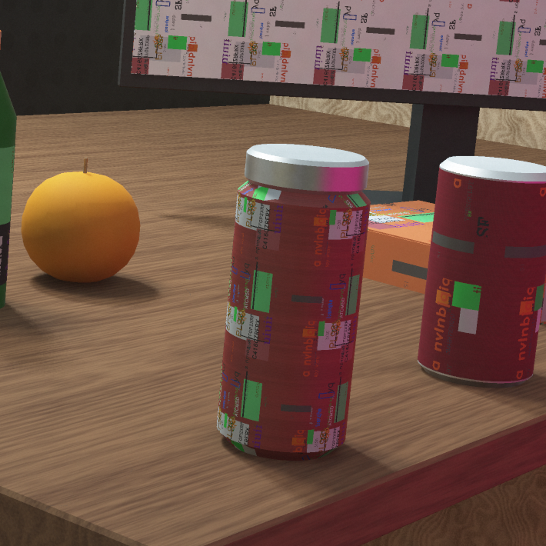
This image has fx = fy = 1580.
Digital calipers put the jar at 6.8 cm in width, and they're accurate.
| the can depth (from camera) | 98.3 cm |
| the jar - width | 6.8 cm |
